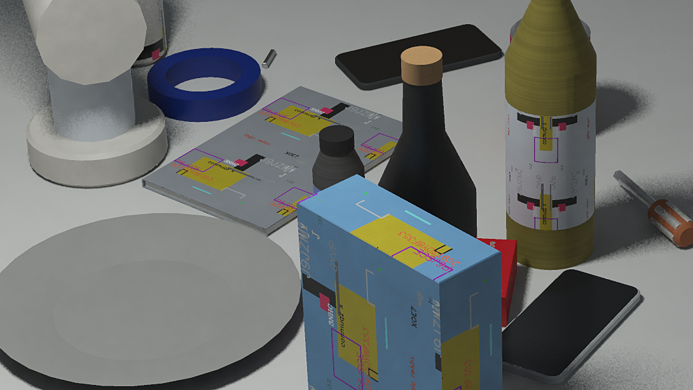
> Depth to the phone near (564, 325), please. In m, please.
~1.87 m
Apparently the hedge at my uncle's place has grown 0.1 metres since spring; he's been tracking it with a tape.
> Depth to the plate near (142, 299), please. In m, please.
~1.94 m
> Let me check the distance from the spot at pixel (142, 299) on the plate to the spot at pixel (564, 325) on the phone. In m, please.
~0.36 m
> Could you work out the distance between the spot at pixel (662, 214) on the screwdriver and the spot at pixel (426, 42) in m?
~0.43 m
